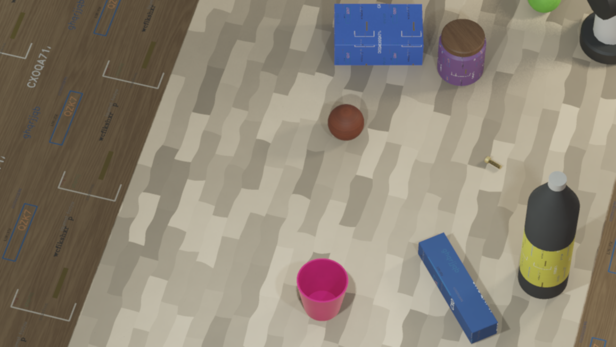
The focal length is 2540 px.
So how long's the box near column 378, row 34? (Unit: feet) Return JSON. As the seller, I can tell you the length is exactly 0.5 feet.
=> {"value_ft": 0.5}
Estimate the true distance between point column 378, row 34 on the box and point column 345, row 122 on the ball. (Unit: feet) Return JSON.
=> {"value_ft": 0.6}
